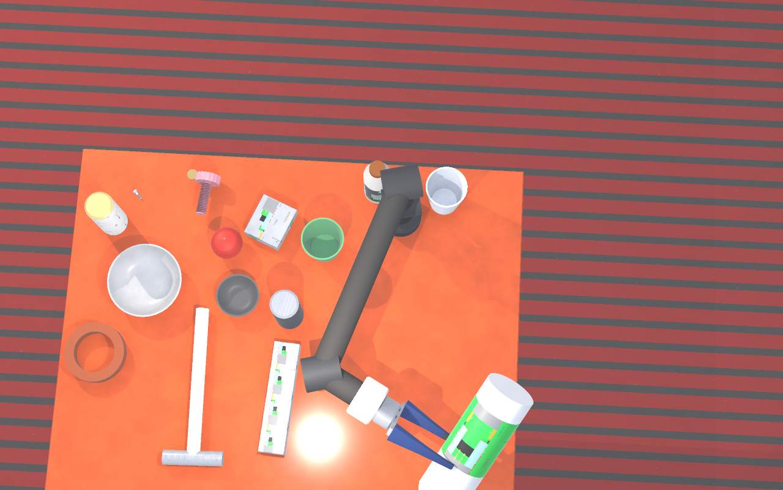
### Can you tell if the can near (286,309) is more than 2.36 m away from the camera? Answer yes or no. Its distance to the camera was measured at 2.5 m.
yes

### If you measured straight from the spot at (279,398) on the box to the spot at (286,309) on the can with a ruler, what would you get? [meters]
approximately 0.21 m

